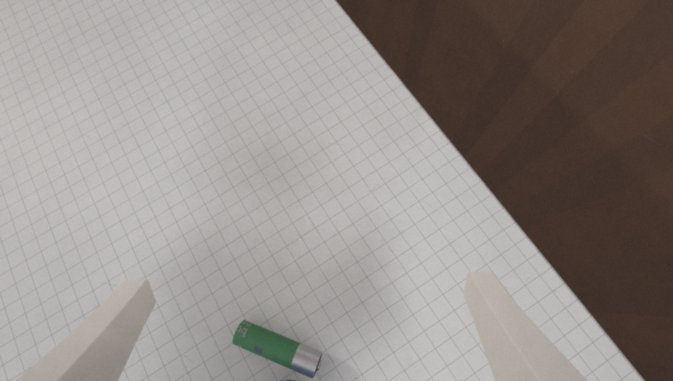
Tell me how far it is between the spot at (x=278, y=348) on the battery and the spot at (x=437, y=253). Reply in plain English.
Looks like 10.9cm.
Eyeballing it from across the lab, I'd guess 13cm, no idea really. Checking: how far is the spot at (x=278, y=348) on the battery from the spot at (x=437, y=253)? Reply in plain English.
The distance is about 10.9cm.
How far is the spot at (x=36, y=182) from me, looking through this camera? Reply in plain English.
Its depth is about 25.2cm.
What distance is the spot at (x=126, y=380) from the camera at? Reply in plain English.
It's about 21.1cm away.
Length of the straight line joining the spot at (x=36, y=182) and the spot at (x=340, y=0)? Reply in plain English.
approx 96cm
